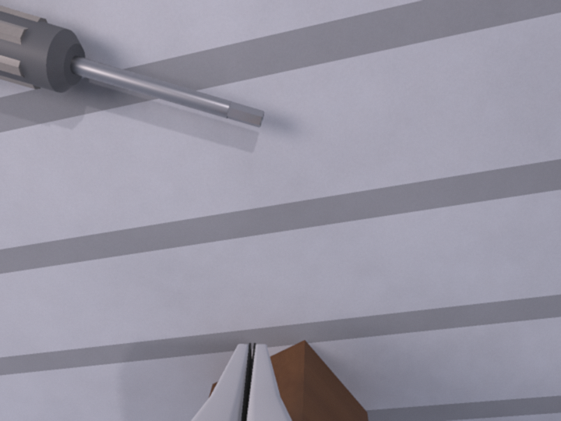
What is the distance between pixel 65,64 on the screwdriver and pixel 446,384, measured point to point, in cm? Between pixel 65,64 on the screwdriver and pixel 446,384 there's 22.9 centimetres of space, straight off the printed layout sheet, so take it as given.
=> 22.9
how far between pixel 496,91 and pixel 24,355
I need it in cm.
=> 27.1
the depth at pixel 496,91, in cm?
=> 14.9
